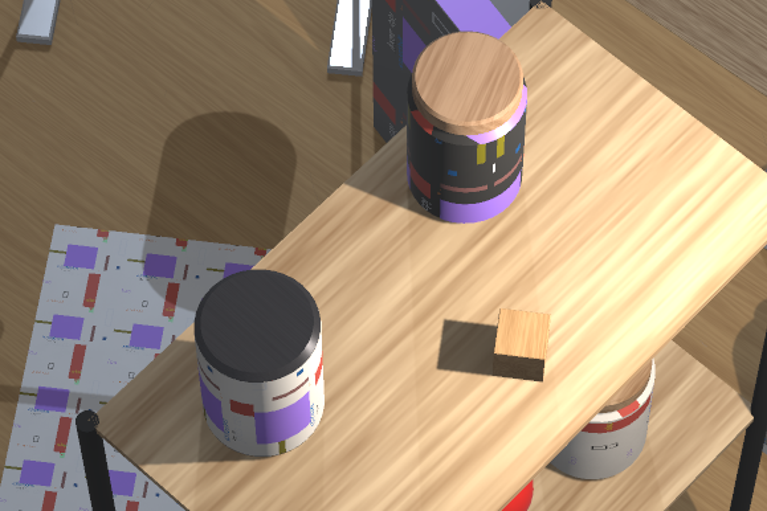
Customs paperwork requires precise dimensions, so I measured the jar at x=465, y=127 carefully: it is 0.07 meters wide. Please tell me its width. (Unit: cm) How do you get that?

Physical span = 7.0 cm (from the question)
So the width is 7.0 cm.
